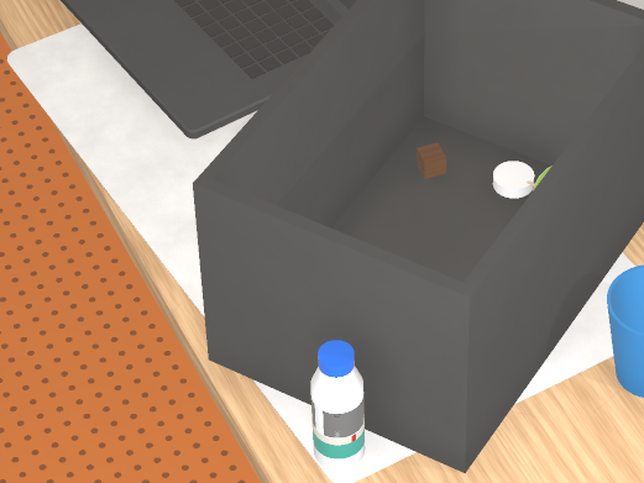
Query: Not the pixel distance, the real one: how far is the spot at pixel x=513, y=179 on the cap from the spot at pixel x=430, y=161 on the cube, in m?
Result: 0.08 m
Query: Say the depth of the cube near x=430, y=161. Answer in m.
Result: 2.31 m
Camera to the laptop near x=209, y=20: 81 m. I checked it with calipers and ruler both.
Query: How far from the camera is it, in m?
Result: It looks closer to 2.48 m, so I'd double-check that 81 m.
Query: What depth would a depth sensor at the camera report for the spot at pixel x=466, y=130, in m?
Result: 2.37 m
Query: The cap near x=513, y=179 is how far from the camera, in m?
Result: 2.31 m
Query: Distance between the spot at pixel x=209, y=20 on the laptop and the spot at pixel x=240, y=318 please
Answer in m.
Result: 0.47 m
